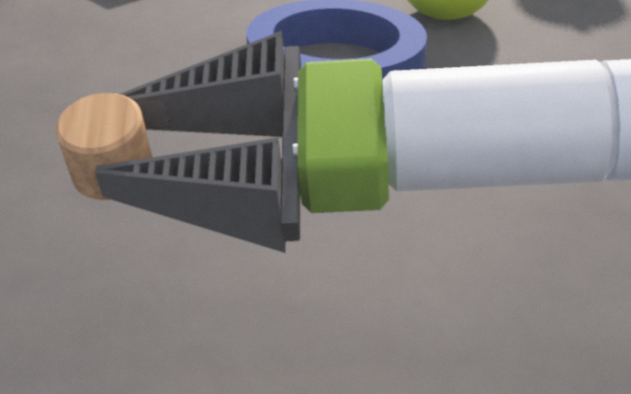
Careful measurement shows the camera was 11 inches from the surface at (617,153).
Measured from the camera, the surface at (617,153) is 11 inches away.
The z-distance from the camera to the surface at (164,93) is 11.8 inches.
